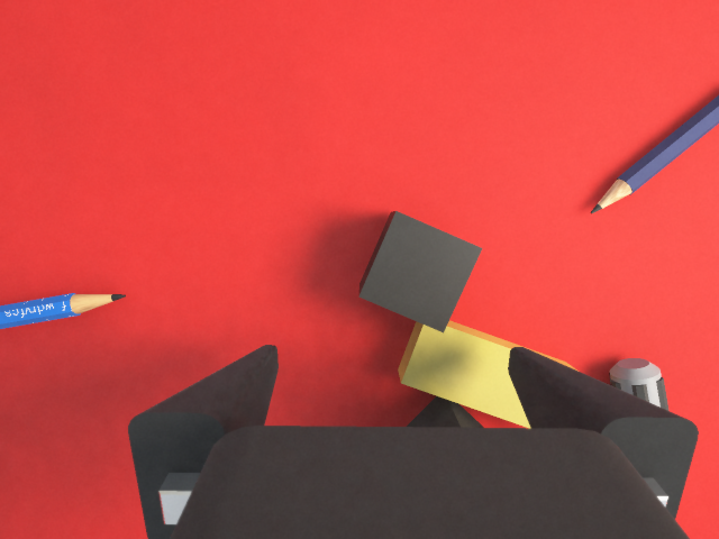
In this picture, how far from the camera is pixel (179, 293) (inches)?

The distance between the lens and pixel (179, 293) is 7 inches.

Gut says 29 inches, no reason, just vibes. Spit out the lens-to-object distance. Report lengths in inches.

The distance between the lens and pixel (179, 293) is 7 inches.

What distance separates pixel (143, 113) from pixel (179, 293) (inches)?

A straight line from pixel (143, 113) to pixel (179, 293) would be 2.7 inches long.

